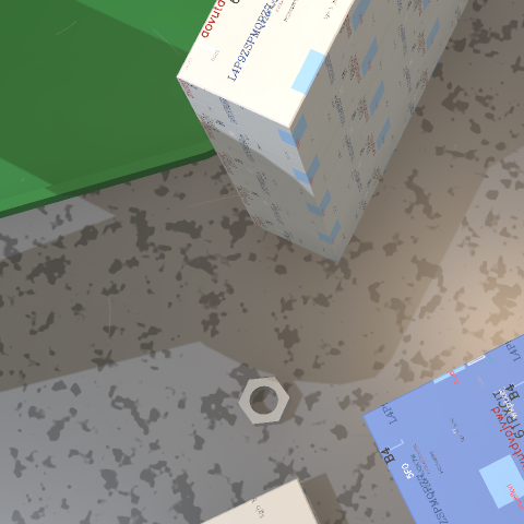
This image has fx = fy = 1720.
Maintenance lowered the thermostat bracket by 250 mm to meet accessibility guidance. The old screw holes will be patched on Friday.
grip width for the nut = 25 mm
